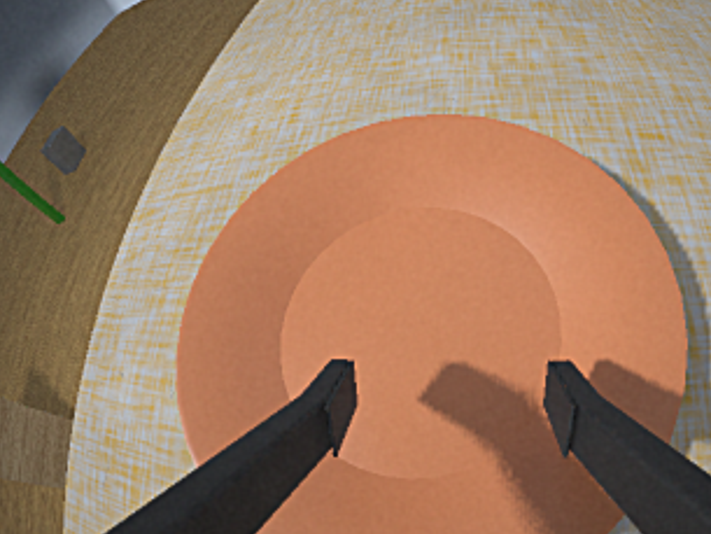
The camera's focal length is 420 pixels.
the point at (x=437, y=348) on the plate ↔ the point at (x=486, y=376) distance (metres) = 0.019
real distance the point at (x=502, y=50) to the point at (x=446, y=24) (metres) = 0.049
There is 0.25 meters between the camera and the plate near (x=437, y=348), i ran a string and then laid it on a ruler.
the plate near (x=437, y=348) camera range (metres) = 0.25
